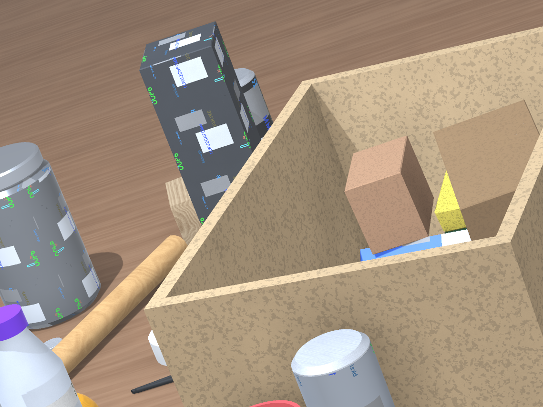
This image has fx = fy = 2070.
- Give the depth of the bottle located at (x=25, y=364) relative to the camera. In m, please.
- about 1.47m
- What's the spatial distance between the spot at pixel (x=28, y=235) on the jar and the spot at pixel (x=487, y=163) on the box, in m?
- about 0.48m
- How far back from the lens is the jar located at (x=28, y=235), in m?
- about 1.84m
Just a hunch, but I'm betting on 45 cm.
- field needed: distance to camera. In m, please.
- about 1.84m
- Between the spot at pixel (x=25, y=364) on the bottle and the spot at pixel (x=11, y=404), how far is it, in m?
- about 0.03m
